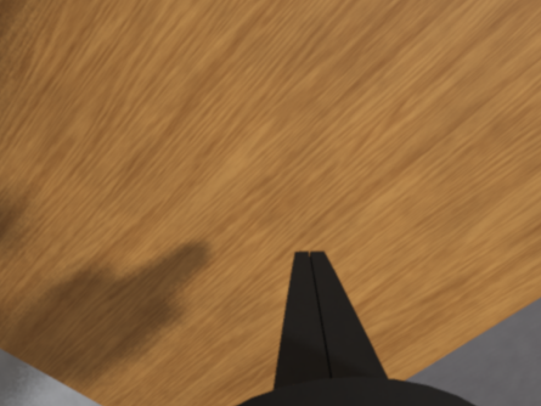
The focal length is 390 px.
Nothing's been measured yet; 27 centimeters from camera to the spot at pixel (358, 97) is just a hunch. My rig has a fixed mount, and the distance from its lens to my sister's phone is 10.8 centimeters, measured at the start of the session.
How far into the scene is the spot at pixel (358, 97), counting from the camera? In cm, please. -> Roughly 23.6 centimeters from the viewpoint.
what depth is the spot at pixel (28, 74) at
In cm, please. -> Maybe 23.3 centimeters.
